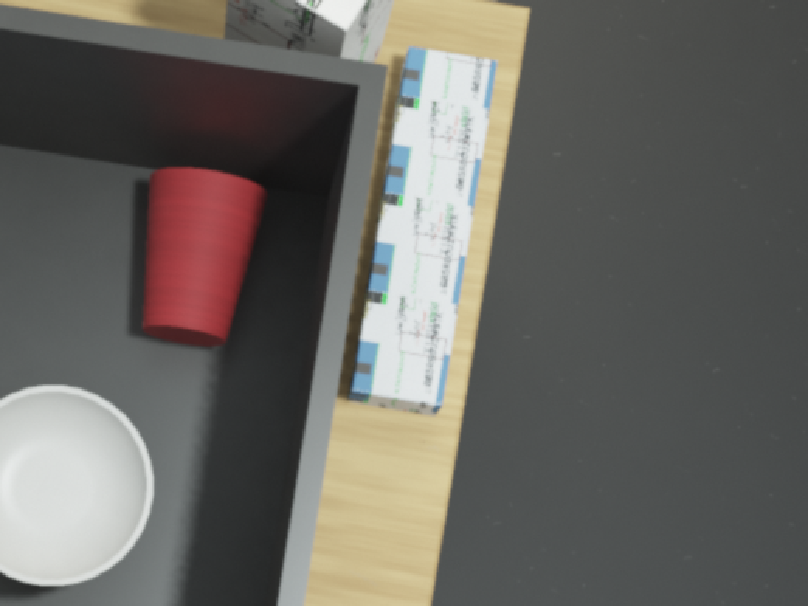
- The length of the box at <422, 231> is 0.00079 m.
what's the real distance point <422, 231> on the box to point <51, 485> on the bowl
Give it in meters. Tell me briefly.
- Around 0.25 m, point to point.
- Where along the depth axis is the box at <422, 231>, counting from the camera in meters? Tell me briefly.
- It's about 1.34 m away.
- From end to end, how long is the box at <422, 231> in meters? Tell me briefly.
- It looks closer to 0.2 m, so I'd double-check that 0.00079 m.
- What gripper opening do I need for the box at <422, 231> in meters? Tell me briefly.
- Looks like 0.05 m.
